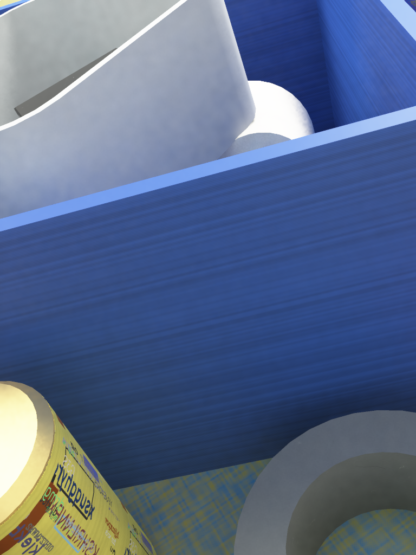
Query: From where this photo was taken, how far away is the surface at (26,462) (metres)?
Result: 0.194 metres.
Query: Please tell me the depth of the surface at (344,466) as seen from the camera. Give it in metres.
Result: 0.249 metres.
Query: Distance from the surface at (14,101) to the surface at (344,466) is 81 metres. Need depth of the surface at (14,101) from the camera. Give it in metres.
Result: 0.401 metres.
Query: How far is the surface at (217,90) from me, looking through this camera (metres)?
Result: 0.304 metres.
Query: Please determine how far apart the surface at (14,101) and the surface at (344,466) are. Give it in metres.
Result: That 81 metres doesn't fit this picture. I'd estimate 0.307 metres.
